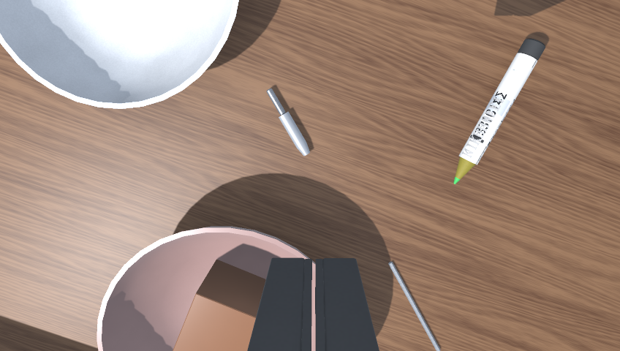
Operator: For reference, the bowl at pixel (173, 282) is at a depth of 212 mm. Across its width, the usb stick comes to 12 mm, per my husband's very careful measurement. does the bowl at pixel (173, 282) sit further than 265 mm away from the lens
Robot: no
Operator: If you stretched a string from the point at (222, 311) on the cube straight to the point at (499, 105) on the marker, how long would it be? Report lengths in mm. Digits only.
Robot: 153
